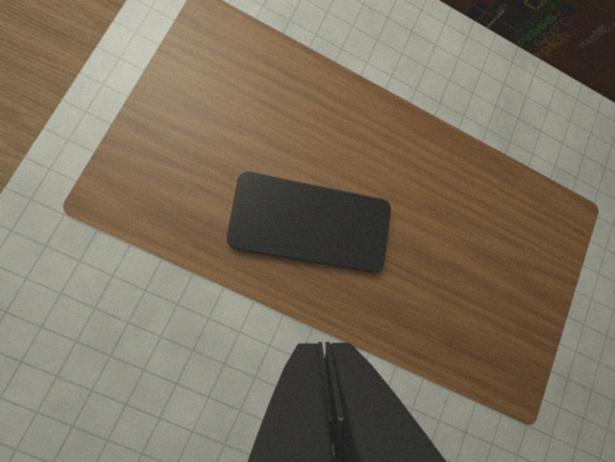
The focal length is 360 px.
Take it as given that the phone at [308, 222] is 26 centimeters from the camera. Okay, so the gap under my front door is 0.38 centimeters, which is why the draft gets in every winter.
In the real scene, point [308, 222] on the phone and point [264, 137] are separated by 7 centimeters, point to point.
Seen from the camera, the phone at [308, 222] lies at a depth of 26 centimeters.
